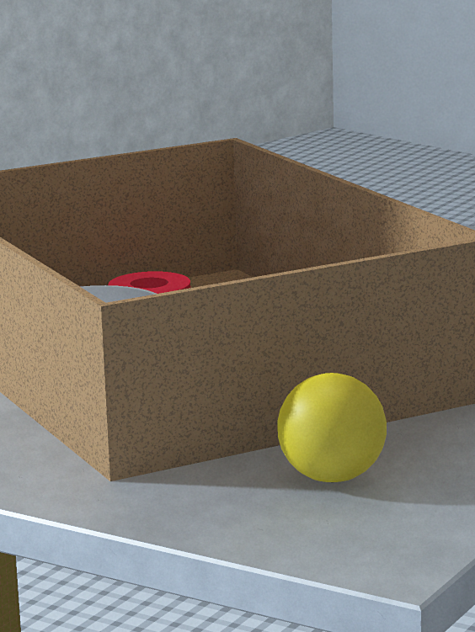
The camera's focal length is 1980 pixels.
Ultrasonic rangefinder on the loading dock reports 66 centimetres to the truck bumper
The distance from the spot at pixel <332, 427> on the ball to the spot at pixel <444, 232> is 25 centimetres.
